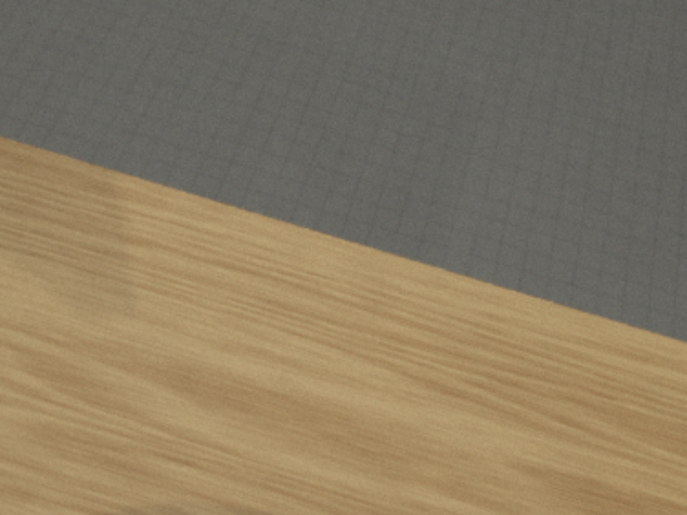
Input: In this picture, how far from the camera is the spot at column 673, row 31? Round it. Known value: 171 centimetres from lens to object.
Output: 171 centimetres
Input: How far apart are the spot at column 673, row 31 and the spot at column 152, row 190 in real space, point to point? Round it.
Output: 163 centimetres
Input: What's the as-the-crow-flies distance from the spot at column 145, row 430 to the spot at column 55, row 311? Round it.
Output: 5 centimetres
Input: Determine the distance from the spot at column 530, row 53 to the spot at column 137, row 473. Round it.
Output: 150 centimetres
